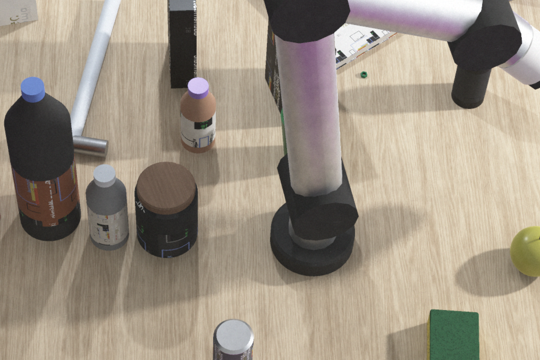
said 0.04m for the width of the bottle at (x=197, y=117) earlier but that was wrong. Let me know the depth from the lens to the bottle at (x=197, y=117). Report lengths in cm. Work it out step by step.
Actual size ≈ 5.1 cm
Opposite edges: (180, 115), (215, 115)
Apparent size = 215 - 180 = 35 px
Focal length ≈ 1550 px
Depth = focal length · actual size / apparent size = 1550 · 5.1 / 35 = 225.9 cm
